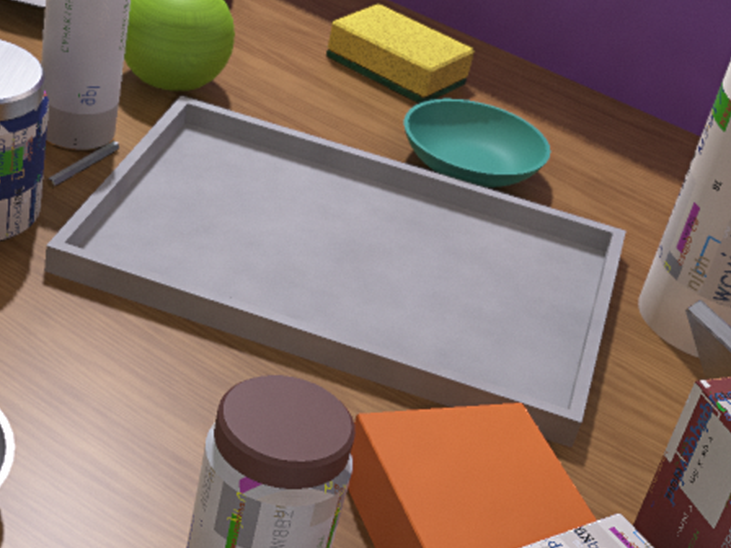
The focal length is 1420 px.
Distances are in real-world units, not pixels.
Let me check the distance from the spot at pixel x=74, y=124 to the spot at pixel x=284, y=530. A straight line from the spot at pixel x=74, y=124 to the spot at pixel x=284, y=530 would be 431 mm long.
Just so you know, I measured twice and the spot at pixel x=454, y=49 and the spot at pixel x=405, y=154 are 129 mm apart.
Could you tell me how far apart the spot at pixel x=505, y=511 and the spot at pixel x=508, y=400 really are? Measured point to point, the spot at pixel x=505, y=511 and the spot at pixel x=508, y=400 are 120 mm apart.
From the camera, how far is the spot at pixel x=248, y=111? The range from the camera to the spot at pixel x=248, y=111 is 1024 mm.
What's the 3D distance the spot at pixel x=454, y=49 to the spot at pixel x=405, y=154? The straight-line distance between the spot at pixel x=454, y=49 and the spot at pixel x=405, y=154 is 129 mm.
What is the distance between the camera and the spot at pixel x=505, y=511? The depth of the spot at pixel x=505, y=511 is 666 mm.
